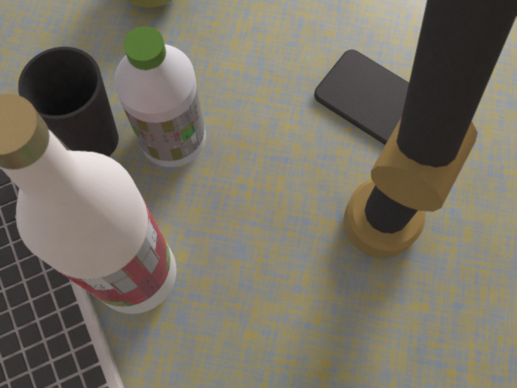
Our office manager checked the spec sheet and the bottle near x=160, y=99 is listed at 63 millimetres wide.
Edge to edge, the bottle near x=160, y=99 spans 63 millimetres.
